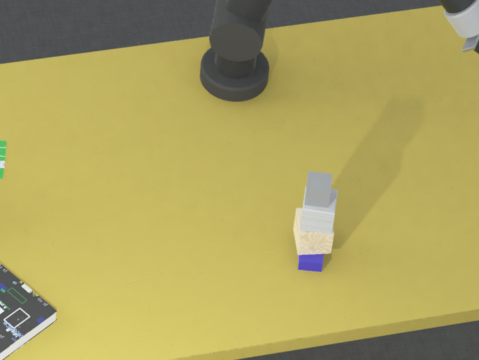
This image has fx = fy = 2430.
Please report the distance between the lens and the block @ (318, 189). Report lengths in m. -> Approximately 3.91 m.
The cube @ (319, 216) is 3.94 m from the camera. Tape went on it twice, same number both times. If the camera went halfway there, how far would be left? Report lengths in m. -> That would be 1.97 m.
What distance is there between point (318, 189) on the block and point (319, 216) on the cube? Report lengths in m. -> I get 0.05 m.
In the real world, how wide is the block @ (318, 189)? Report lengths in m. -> 0.04 m wide.
